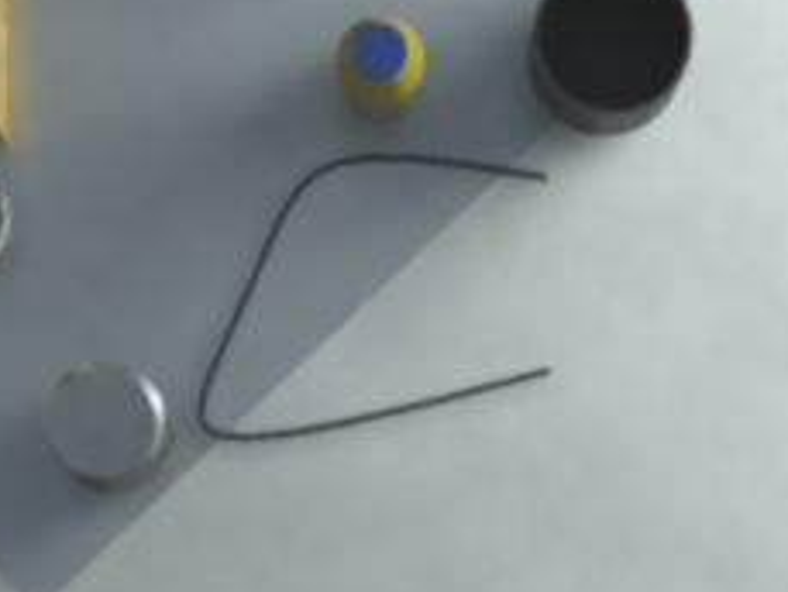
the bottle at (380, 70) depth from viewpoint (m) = 2.9
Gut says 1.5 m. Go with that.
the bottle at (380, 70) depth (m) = 2.9
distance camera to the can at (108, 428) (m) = 2.9
